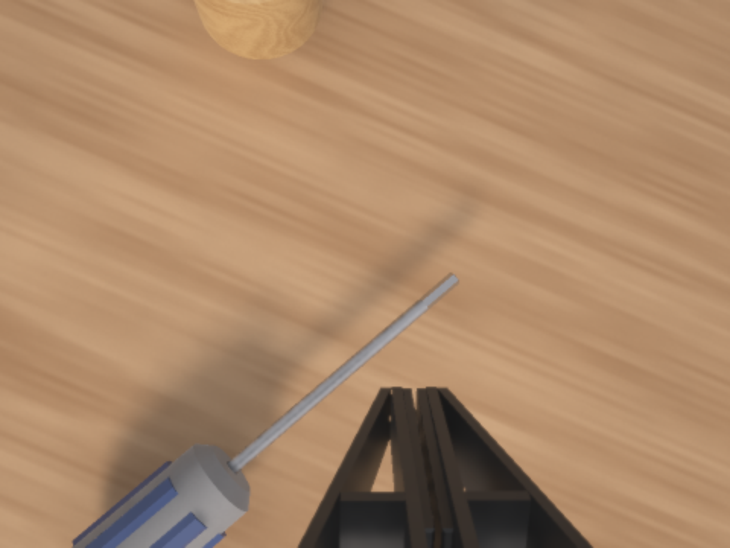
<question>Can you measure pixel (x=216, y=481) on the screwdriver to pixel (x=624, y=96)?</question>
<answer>5.5 inches.</answer>
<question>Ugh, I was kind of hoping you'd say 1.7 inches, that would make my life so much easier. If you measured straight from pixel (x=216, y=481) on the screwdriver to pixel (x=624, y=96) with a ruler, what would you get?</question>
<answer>5.5 inches.</answer>
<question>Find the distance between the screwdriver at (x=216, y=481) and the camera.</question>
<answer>5.7 inches.</answer>
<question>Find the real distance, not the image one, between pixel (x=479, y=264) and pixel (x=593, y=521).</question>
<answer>2.7 inches.</answer>
